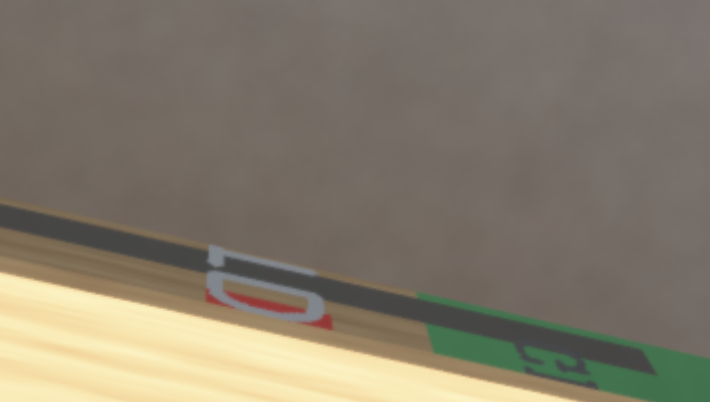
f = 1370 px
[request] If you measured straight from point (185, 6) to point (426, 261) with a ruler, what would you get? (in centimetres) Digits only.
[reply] 26
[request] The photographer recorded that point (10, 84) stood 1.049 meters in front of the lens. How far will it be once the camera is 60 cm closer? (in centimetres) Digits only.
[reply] 44.9
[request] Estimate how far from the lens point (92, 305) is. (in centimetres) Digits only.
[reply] 24.6
